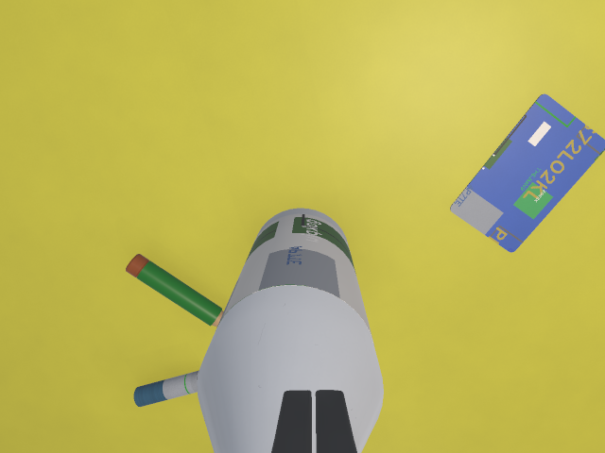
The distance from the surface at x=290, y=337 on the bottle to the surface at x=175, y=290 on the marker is 16.3 cm.
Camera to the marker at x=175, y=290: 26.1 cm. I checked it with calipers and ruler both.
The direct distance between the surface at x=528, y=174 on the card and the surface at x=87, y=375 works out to 33.9 cm.
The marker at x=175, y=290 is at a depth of 26.1 cm.
